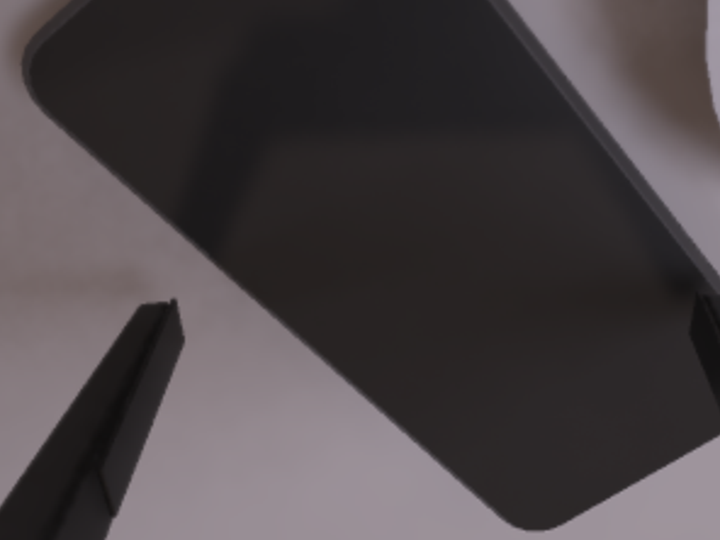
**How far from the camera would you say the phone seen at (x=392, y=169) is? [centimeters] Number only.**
14.7

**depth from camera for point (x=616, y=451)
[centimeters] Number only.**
18.3

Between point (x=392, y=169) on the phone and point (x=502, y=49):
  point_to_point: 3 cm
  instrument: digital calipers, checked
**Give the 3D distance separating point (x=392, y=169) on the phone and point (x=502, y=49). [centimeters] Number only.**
3

